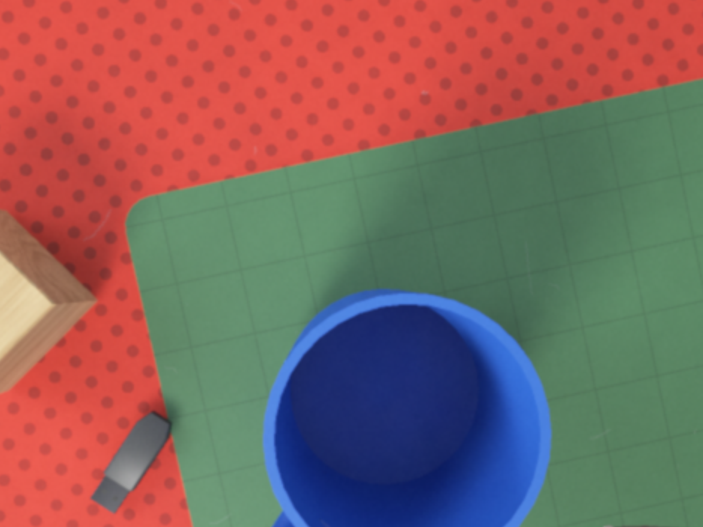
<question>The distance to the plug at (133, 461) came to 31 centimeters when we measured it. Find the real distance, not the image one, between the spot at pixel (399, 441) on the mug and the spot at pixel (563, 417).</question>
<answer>Approximately 6.9 centimeters</answer>
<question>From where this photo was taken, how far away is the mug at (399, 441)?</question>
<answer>Approximately 31.7 centimeters</answer>
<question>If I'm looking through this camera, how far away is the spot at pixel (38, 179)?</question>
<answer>Approximately 32.1 centimeters</answer>
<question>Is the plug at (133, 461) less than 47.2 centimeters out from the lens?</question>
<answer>Yes</answer>
